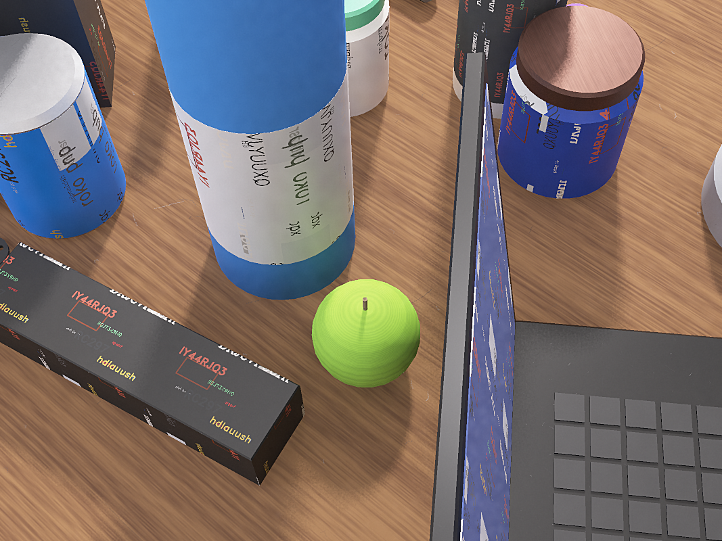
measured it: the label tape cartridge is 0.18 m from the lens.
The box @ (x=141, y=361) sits 0.52 m from the camera.
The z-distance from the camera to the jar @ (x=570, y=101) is 0.54 m.
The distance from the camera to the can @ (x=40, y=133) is 0.52 m.
